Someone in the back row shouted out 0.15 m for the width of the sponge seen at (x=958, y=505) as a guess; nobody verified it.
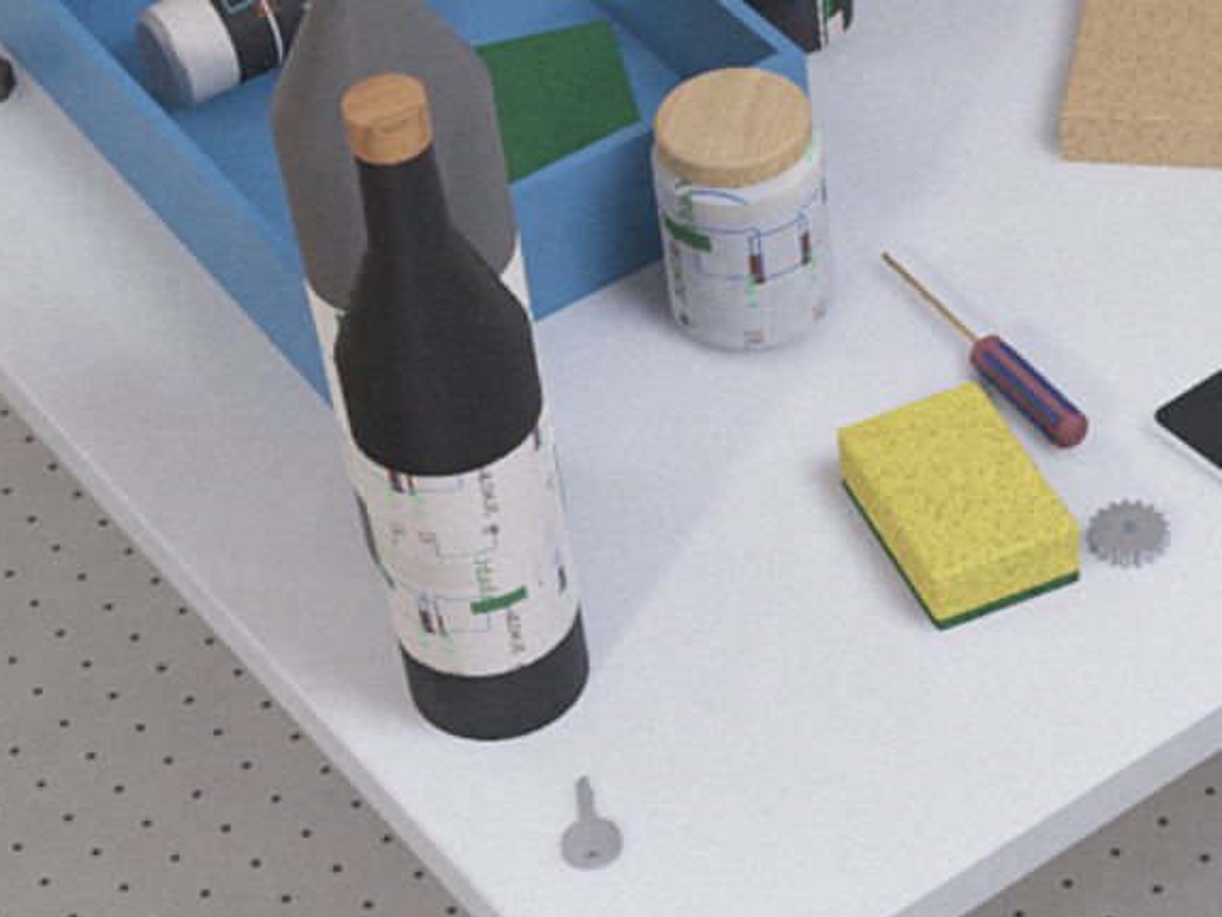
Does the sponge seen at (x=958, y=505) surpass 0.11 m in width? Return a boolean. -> false
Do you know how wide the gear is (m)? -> 0.03 m
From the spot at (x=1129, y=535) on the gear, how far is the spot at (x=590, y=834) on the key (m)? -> 0.26 m
